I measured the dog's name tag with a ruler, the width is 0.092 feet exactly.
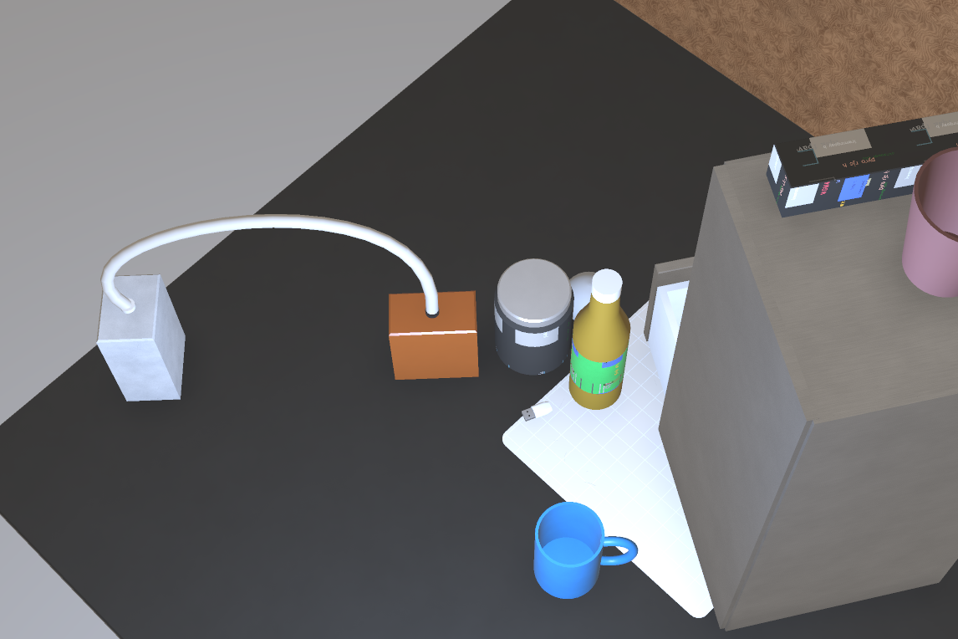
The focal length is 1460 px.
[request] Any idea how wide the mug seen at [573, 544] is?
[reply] about 0.3 feet
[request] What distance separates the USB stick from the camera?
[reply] about 5.3 feet
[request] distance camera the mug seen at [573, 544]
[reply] about 5.1 feet
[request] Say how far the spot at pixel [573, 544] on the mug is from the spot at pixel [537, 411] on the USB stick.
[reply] about 0.5 feet
